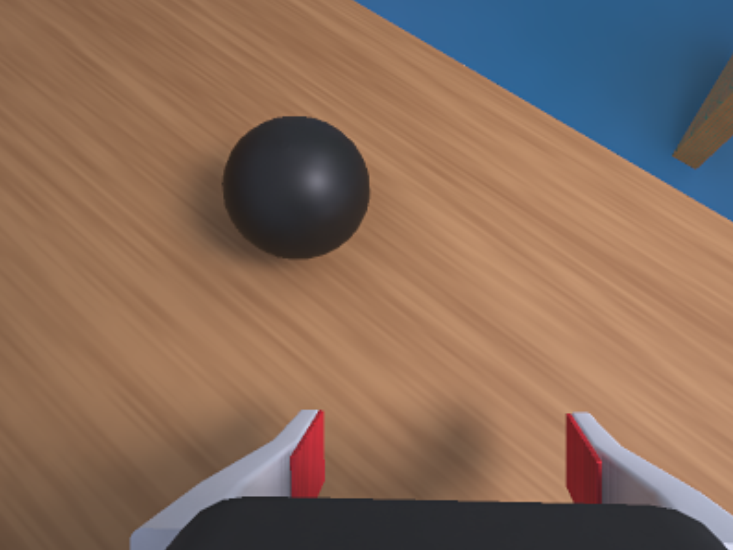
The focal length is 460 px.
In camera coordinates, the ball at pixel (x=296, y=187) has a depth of 6.3 inches.
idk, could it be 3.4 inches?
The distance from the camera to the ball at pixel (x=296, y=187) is 6.3 inches.
